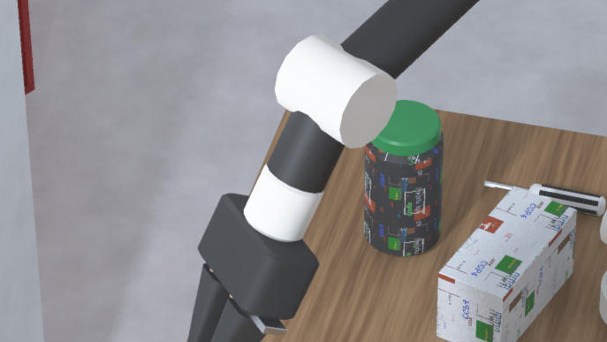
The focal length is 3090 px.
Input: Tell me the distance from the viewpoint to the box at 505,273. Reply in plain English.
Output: Approximately 2.62 meters.
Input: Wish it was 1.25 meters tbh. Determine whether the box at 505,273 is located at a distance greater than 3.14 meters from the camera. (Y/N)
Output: N
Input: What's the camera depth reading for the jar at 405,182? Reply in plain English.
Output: The camera is 2.68 meters from the jar at 405,182.
